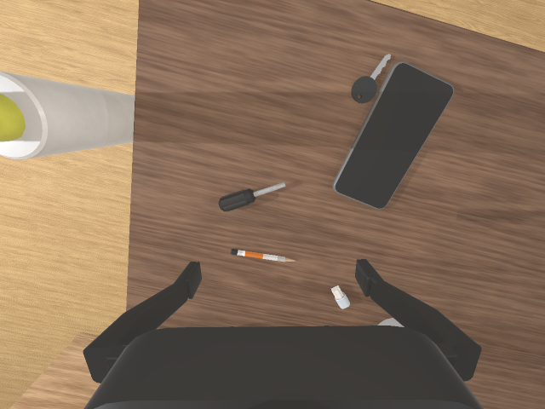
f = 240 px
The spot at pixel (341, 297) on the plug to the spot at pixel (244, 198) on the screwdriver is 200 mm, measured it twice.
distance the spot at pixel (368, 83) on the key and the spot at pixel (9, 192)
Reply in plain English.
Measured point to point, the spot at pixel (368, 83) on the key and the spot at pixel (9, 192) are 1632 mm apart.
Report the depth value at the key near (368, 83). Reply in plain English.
The key near (368, 83) has a depth from the camera of 255 mm.
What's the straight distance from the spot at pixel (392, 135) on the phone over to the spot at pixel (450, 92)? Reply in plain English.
The vector from the spot at pixel (392, 135) on the phone to the spot at pixel (450, 92) has a length of 69 mm.
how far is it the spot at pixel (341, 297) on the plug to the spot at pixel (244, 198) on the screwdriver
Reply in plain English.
Taking depth into account, the spot at pixel (341, 297) on the plug and the spot at pixel (244, 198) on the screwdriver are 200 mm apart.
